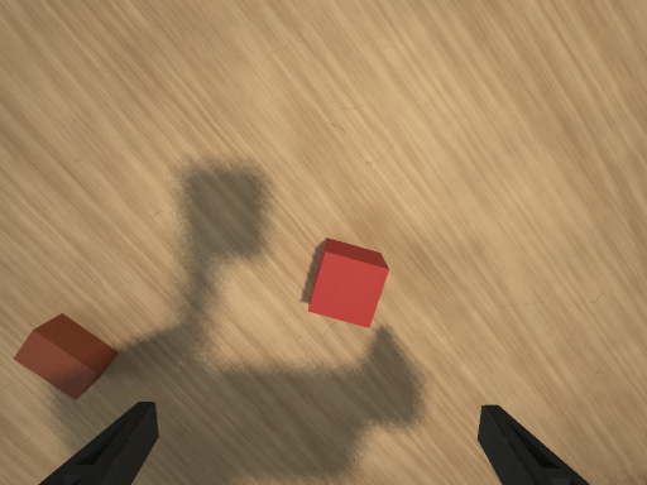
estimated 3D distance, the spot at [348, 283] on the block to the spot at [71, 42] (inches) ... 8.8
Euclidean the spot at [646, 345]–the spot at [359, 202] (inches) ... 9
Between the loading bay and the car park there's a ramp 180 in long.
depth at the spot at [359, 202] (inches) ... 9.4
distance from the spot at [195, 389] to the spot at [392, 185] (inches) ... 8.2
